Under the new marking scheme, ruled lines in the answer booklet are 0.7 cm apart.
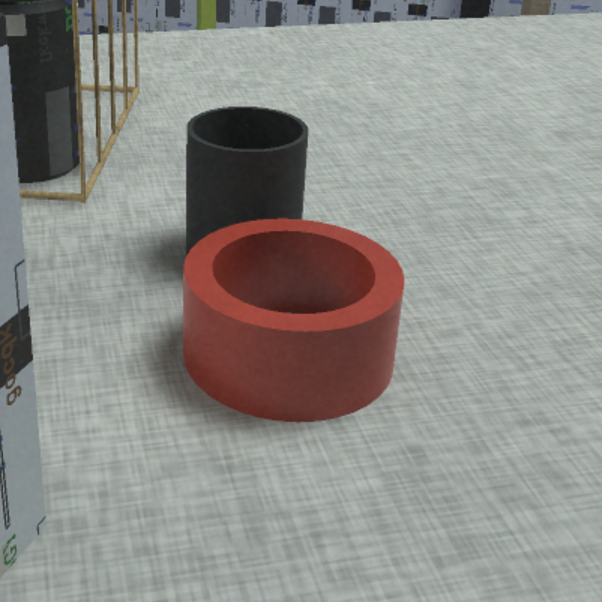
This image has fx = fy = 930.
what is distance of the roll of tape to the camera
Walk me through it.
Physical size ≈ 9.6 cm
Edges: (183, 320), (398, 320)
Apparent size = 398 − 183 = 215 px
Distance from the camera = focal length × physical size ÷ apparent size = 930 × 9.6 ÷ 215 = 41.5 cm
